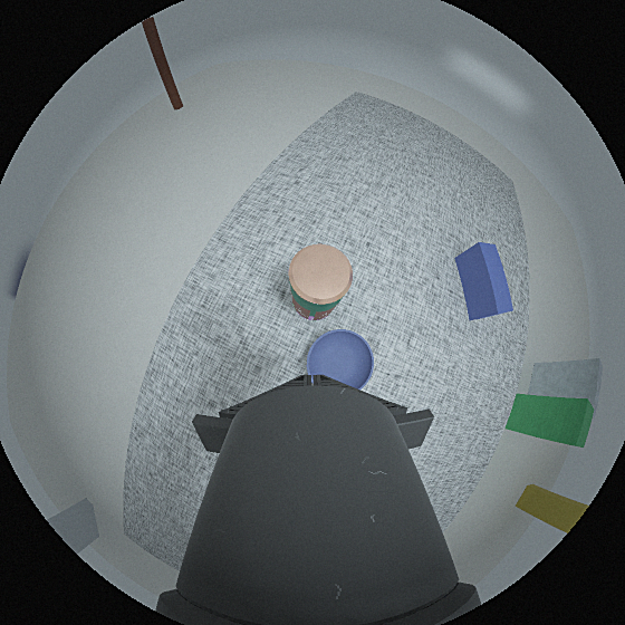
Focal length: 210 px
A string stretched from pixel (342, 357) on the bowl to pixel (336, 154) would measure 44.7 cm.
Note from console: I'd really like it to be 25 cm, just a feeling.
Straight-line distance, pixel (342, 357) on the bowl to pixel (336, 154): 44.7 cm.
